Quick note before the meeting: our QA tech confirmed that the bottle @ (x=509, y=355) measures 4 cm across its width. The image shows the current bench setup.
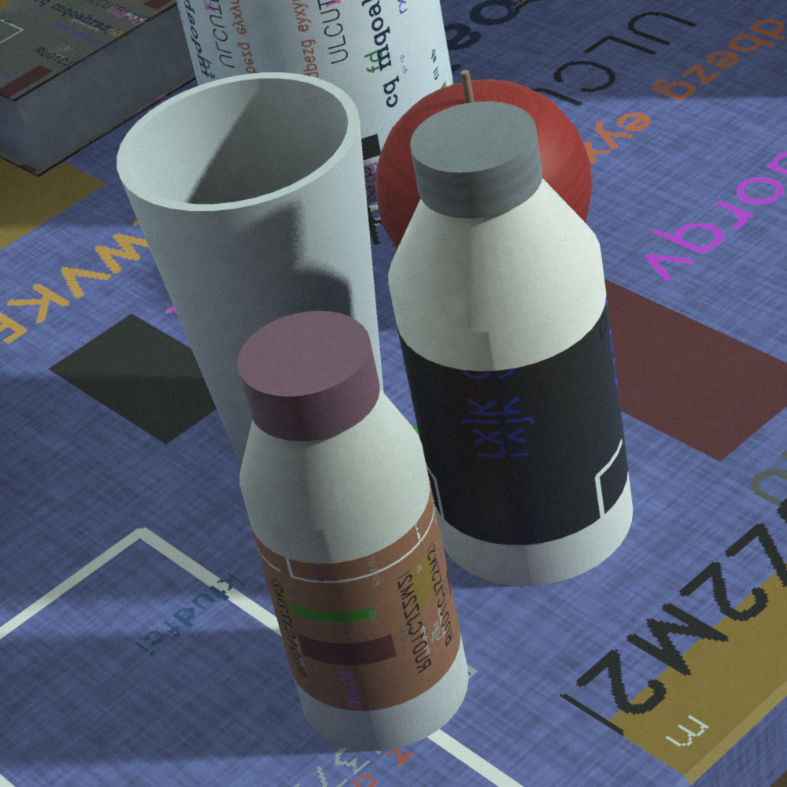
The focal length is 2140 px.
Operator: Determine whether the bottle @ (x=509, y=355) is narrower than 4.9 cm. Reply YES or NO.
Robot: YES.
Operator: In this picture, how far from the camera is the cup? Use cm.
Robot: 42
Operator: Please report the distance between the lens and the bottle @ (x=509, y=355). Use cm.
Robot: 39.5
